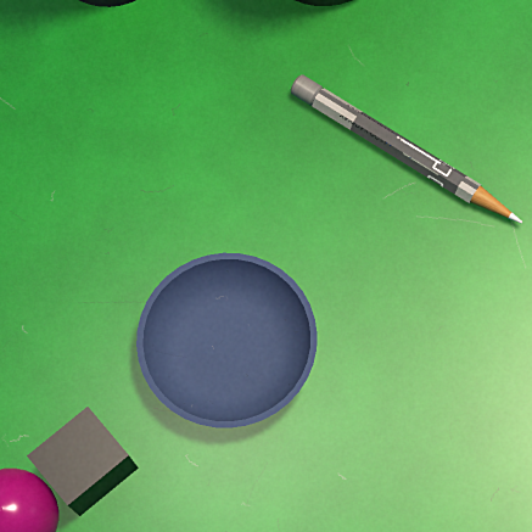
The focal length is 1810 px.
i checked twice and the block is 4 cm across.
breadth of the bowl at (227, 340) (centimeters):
10
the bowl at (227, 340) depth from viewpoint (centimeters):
101
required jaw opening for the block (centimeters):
4
